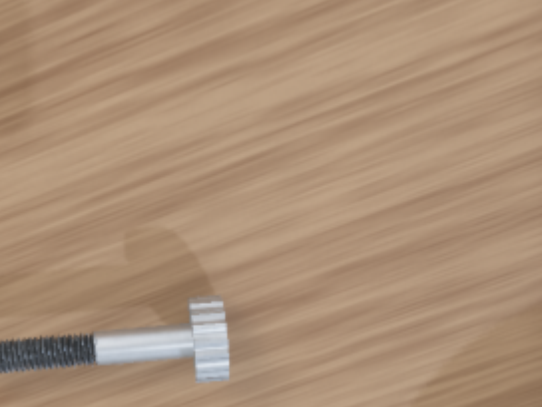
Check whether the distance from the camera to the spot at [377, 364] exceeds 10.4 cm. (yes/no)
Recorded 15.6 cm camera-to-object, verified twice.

Yes.

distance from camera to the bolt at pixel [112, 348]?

13.8 cm.

